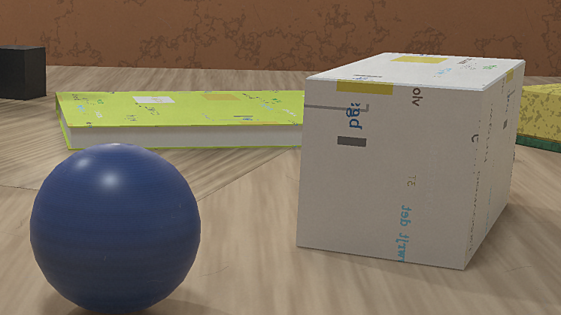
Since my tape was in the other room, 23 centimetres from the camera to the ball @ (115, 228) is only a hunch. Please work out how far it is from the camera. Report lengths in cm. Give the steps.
True size ~ 5.4 cm
Endpoints: (39, 266), (191, 190)
Size in pixels = sqrt((191 - 39)**2 + (266 - 190)**2) = 170 px
Focal length ~ 980 px
Depth = focal length * true size / size in pixels = 980 * 5.4 / 170 = 31.1 cm
